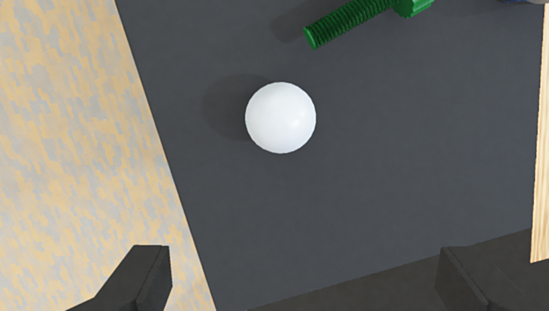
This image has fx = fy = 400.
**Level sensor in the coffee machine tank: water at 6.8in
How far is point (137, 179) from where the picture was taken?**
41.3in.

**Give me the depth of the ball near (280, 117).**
11.7in.

